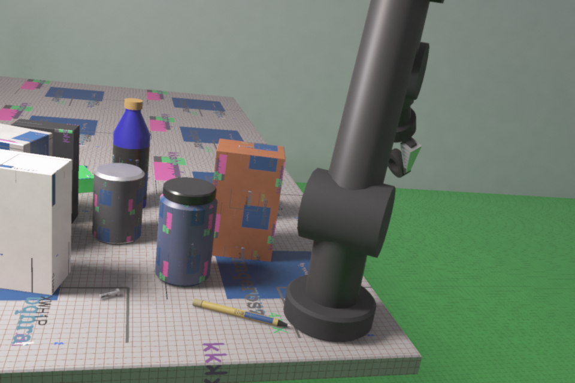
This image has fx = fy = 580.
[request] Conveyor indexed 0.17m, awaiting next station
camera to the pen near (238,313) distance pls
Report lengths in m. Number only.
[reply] 0.736
